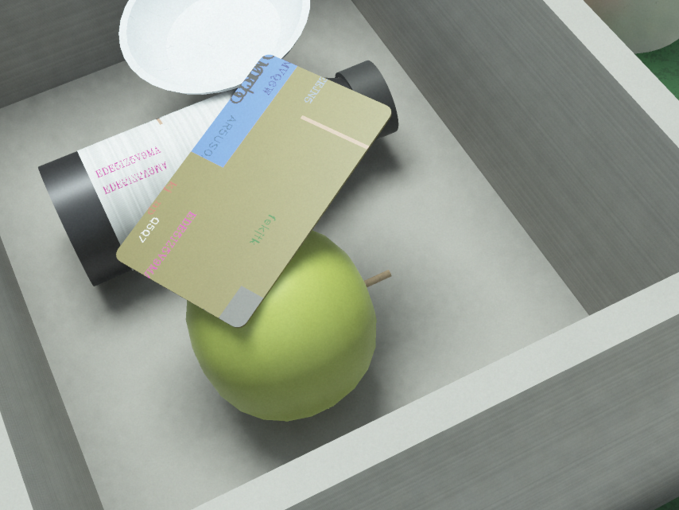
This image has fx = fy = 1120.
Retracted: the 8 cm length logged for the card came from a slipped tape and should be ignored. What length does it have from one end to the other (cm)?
8.6 cm
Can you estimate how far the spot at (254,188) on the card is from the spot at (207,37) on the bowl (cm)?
11.3 cm
